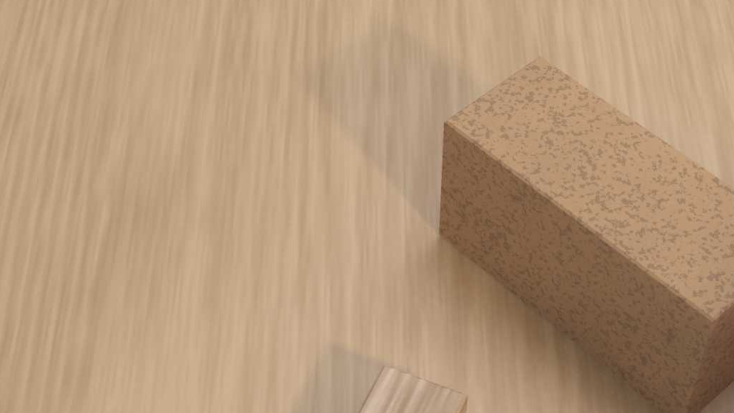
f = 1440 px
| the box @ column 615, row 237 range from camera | 445 mm |
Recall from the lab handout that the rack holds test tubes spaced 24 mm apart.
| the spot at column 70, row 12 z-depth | 606 mm |
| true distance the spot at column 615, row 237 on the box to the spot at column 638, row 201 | 17 mm |
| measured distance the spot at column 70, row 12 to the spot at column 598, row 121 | 245 mm |
